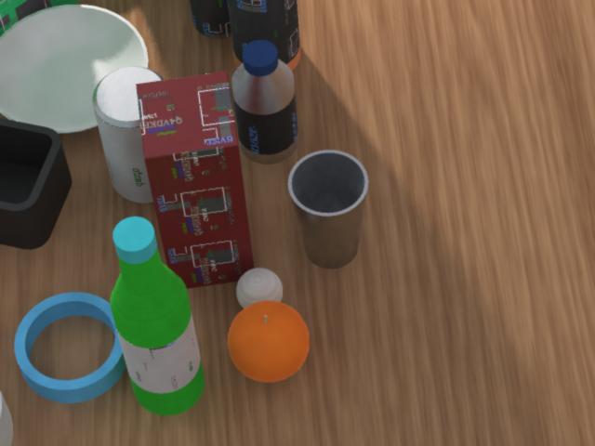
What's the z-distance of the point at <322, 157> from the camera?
1.39 metres

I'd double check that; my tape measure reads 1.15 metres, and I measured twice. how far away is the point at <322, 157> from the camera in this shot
1.15 metres

